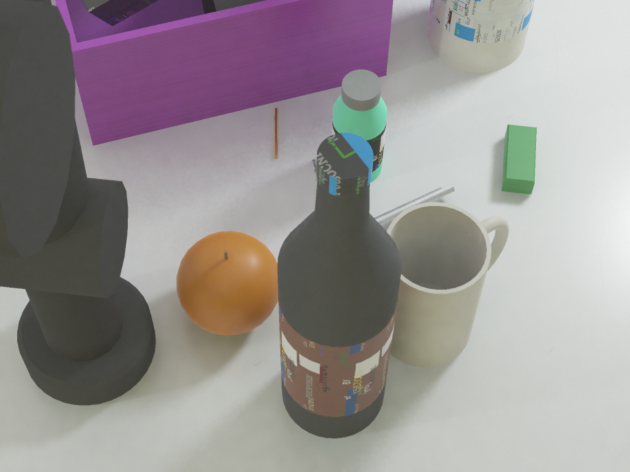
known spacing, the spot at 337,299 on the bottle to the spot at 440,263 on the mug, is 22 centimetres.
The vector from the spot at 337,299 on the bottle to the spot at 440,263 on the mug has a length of 22 centimetres.
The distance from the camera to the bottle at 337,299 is 71 centimetres.
